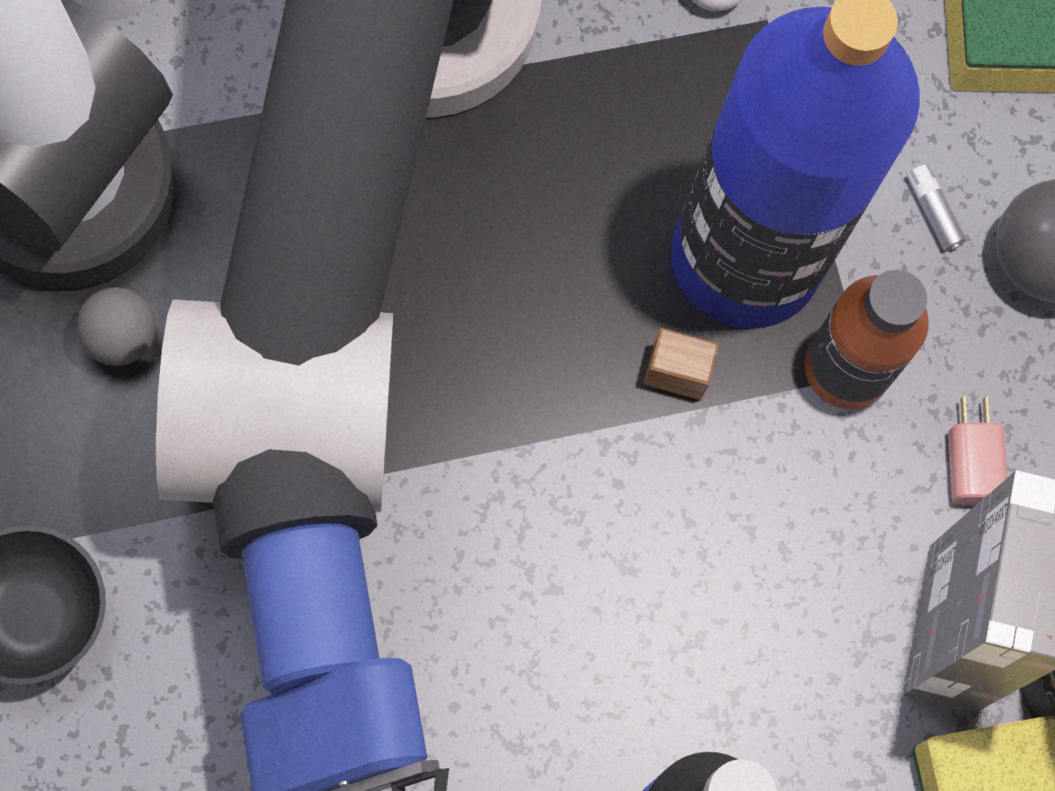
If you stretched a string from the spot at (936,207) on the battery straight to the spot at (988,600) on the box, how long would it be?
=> 29.7 centimetres
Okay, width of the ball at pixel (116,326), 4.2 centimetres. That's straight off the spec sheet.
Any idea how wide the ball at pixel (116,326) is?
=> 4.2 centimetres
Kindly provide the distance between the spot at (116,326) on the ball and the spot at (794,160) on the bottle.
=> 38.9 centimetres
